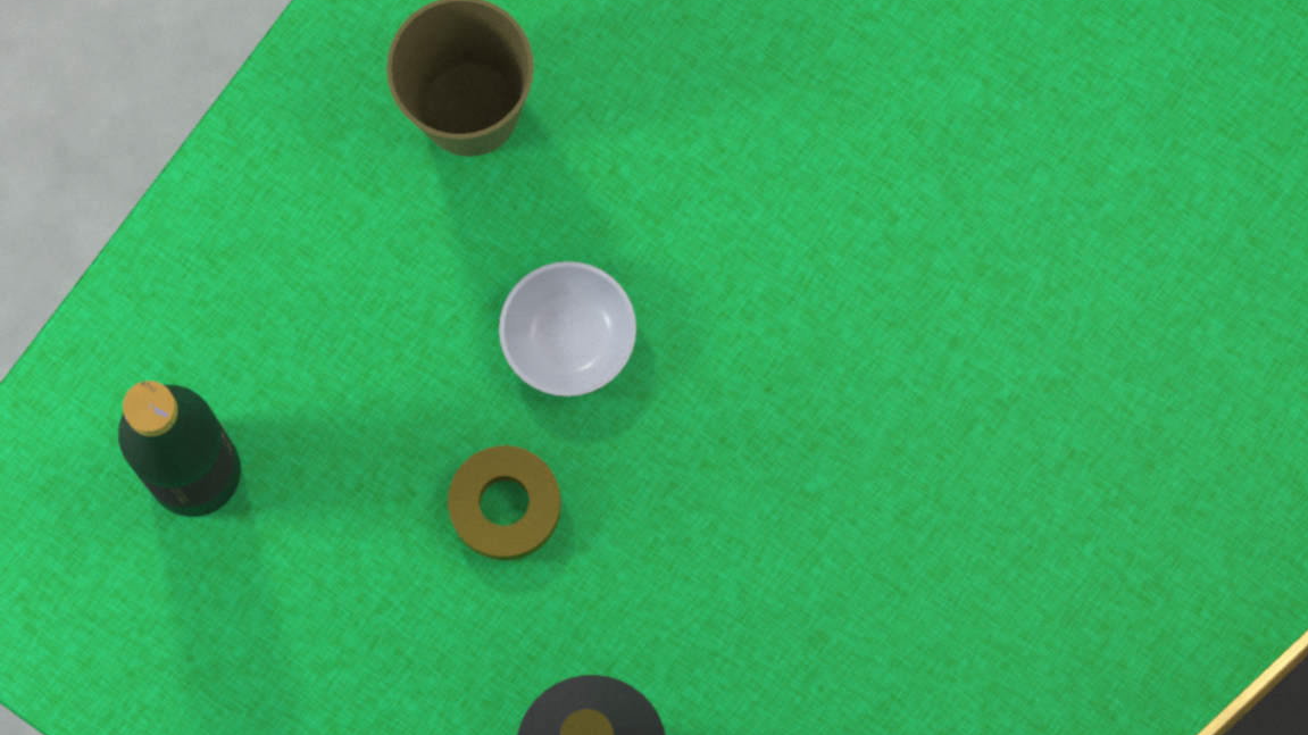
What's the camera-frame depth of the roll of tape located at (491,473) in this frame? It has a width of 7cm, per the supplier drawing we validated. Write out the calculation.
Actual size = 7.0 cm (as stated)
Opposite edges: (448, 502), (560, 502)
Apparent size = 560 - 448 = 112 px
Focal length ≈ 4830 px
Depth = focal length · actual size / apparent size = 4830 · 7.0 / 112 = 301.9 cm
